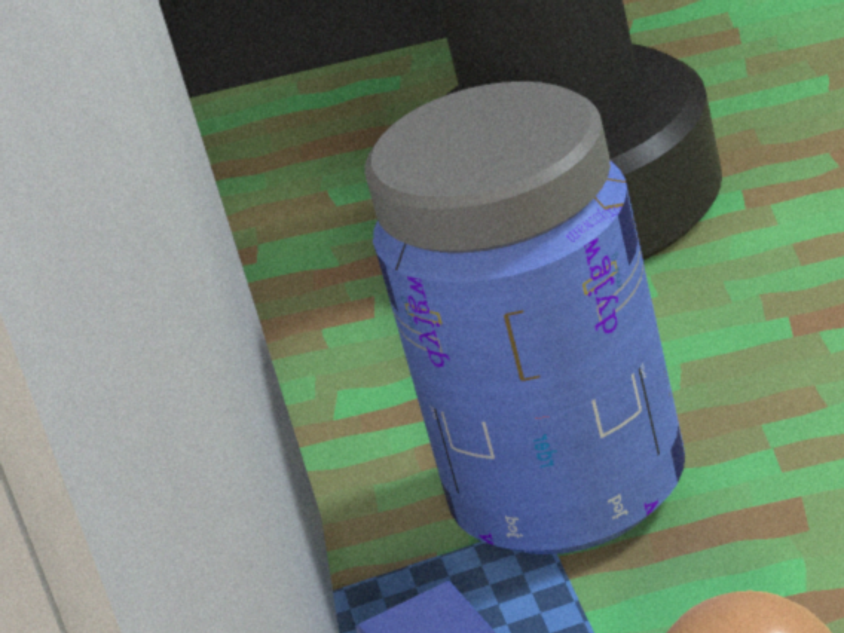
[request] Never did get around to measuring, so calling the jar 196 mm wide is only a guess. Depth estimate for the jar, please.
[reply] ~597 mm
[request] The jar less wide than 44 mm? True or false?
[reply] False
